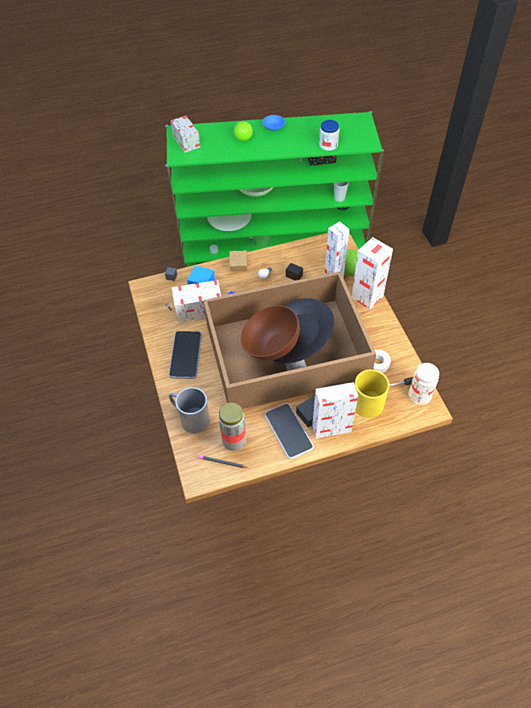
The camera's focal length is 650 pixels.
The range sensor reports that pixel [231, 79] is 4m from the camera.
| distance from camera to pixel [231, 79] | 4m |
